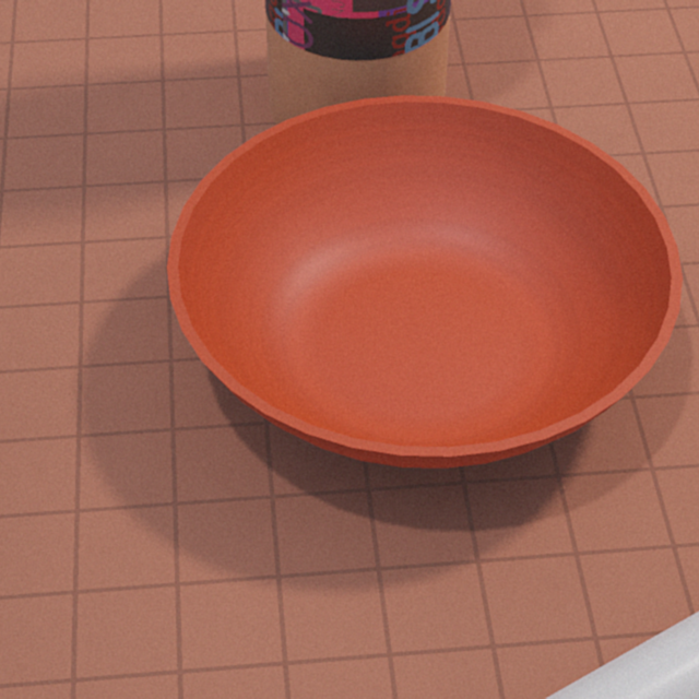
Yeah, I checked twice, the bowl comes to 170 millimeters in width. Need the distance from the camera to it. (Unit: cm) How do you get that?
Real size ~ 17.0 cm (your figure)
Endpoints: (168, 282), (682, 282)
Apparent size = 682 - 168 = 514 px
Focal length ~ 1650 px
Depth = focal length * real size / apparent size = 1650 * 17.0 / 514 = 54.6 cm
